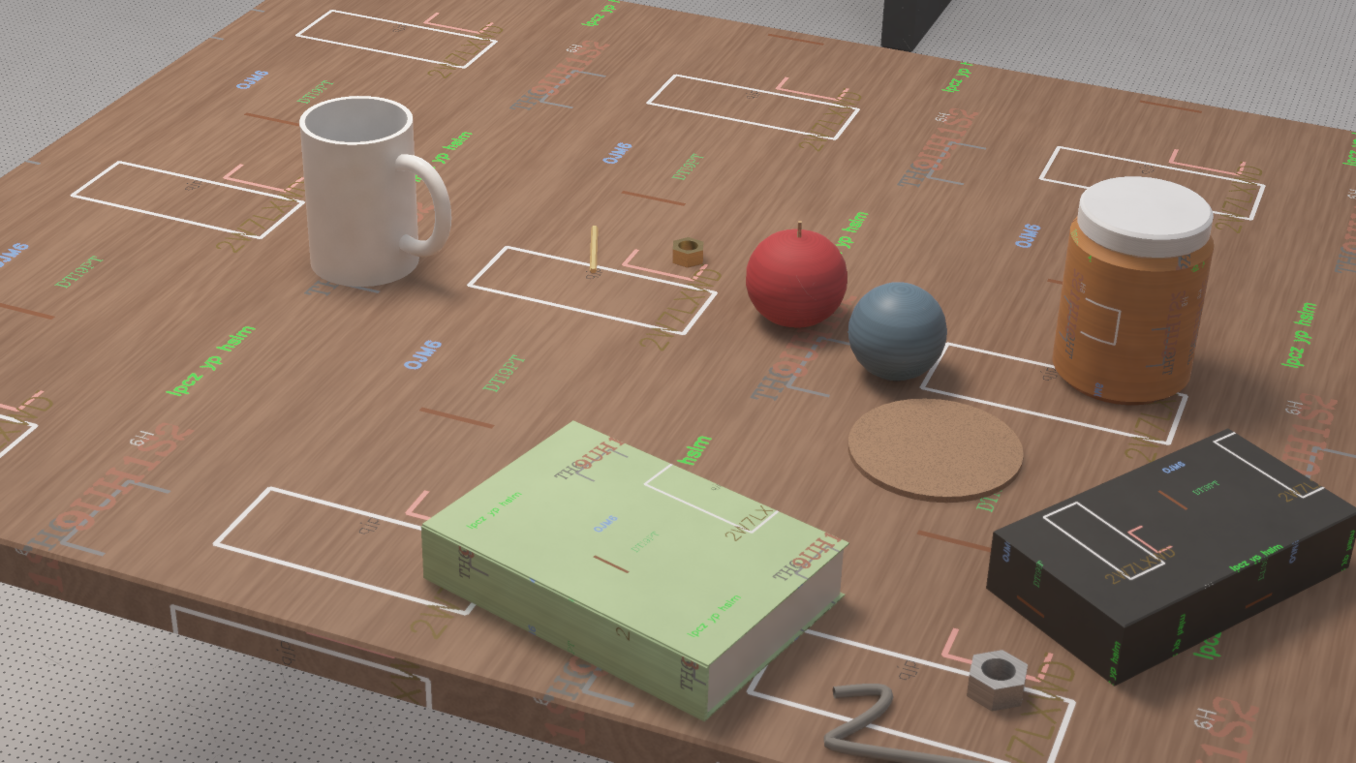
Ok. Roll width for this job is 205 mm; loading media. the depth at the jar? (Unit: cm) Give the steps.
True size ≈ 7.8 cm
Edge pixels: (1063, 279), (1203, 302)
Size in pixels = √((1203 − 1063)² + (302 − 279)²) = 142 px
Focal length ≈ 2150 px
Distance from the camera = focal length × true size ÷ size in pixels = 2150 × 7.8 ÷ 142 = 118.1 cm
